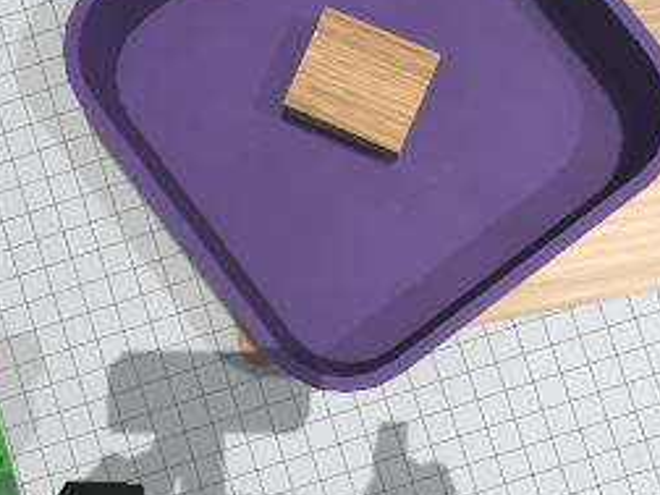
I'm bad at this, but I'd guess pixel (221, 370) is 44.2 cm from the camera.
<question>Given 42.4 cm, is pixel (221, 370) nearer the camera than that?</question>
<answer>yep</answer>
